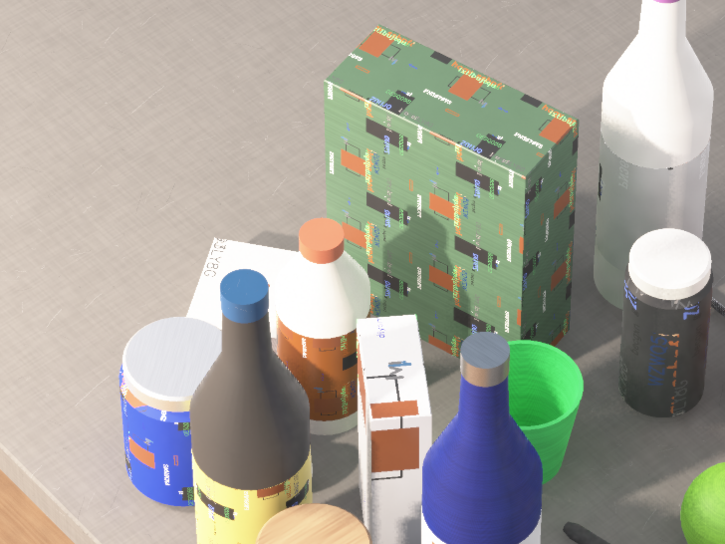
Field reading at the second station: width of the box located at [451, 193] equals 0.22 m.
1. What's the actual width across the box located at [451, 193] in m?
0.22 m
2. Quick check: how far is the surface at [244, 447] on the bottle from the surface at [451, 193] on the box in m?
Approximately 0.34 m
